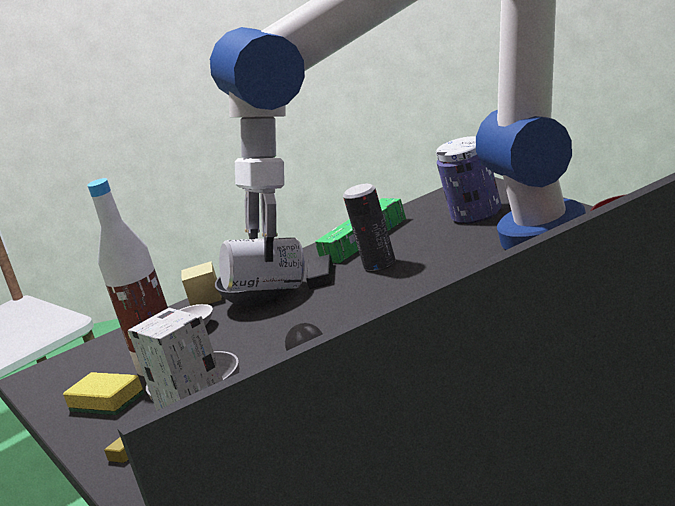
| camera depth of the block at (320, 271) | 241 cm |
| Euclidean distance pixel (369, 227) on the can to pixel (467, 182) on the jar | 20 cm |
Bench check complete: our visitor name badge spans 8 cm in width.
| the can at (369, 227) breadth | 5 cm |
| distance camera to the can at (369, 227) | 236 cm |
